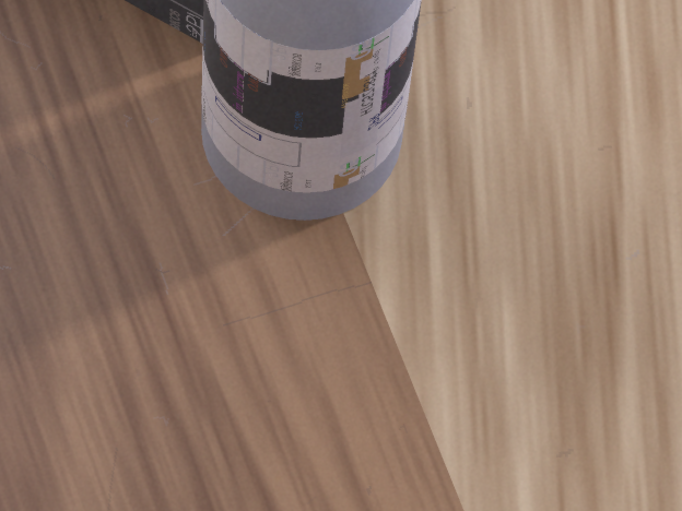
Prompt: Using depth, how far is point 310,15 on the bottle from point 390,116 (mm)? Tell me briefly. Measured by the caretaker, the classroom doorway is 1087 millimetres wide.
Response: It's about 66 millimetres.

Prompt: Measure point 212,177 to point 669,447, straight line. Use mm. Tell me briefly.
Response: Around 126 millimetres.

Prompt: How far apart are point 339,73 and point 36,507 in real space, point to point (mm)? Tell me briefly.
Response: The distance is about 123 millimetres.

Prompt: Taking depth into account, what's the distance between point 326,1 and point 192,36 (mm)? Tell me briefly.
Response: I get 114 millimetres.

